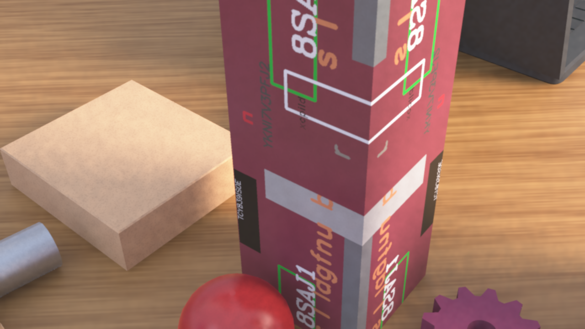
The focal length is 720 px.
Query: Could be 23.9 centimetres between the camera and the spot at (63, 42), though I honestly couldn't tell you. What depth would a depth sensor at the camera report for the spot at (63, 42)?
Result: About 59.9 centimetres.
